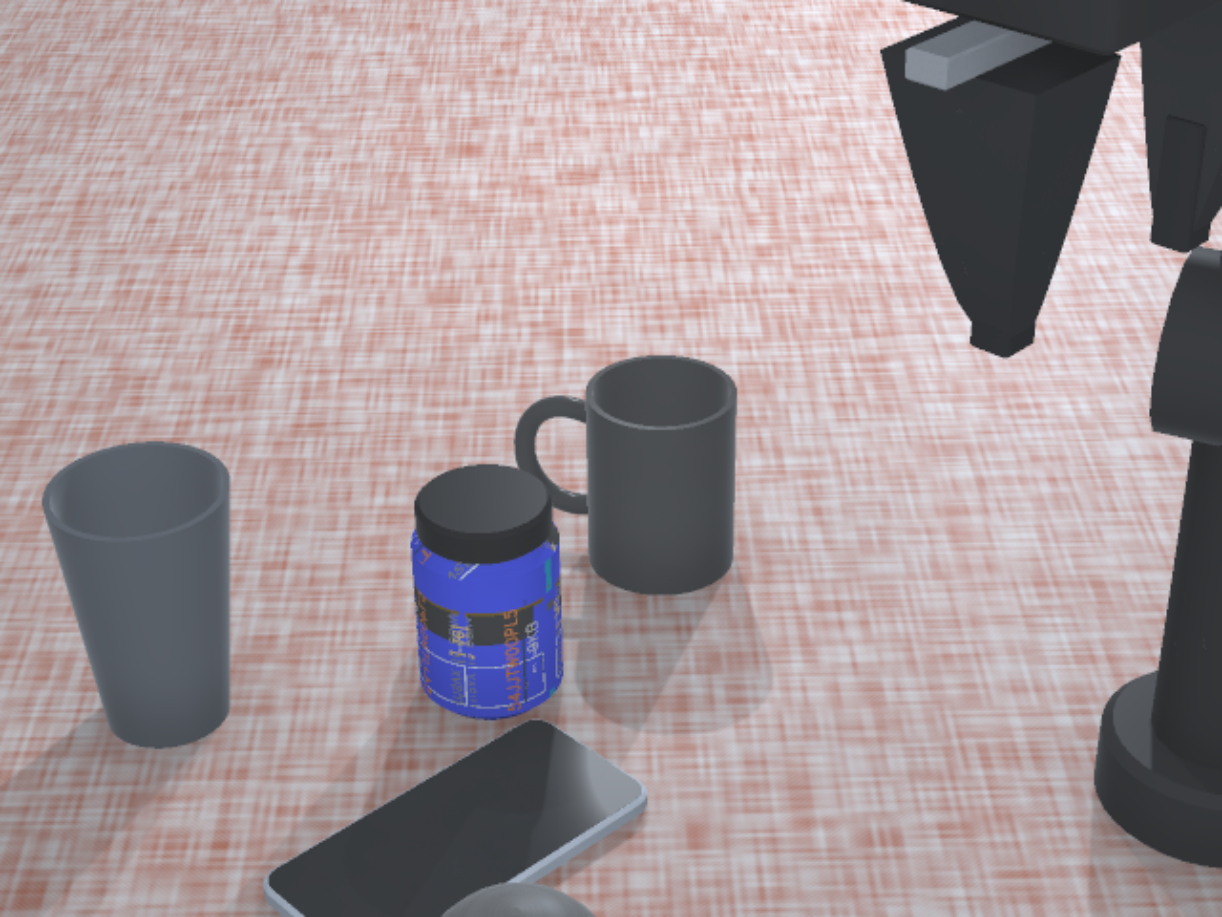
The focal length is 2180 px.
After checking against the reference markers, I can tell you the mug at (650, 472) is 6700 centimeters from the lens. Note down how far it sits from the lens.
Roughly 95.1 centimeters. The 6700 centimeters figure must have the wrong number or unit.

